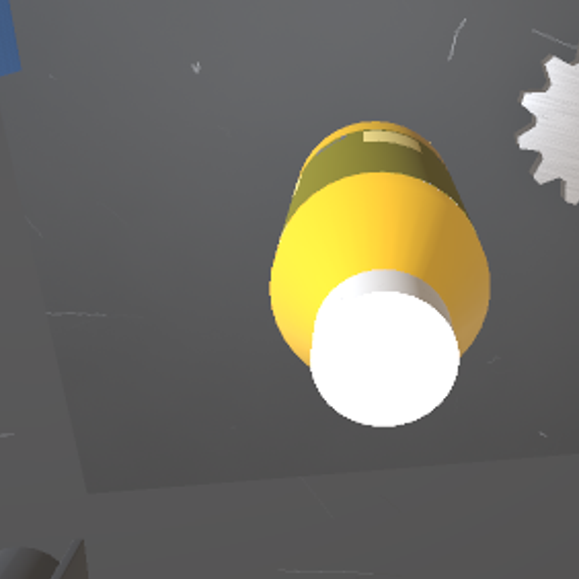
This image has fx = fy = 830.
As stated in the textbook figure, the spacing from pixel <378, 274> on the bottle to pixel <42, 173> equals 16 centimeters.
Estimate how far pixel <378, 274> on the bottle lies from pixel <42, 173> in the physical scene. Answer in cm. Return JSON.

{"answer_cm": 16}

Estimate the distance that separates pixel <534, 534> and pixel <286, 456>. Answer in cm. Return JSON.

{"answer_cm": 11}

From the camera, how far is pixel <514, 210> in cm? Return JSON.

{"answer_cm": 28}

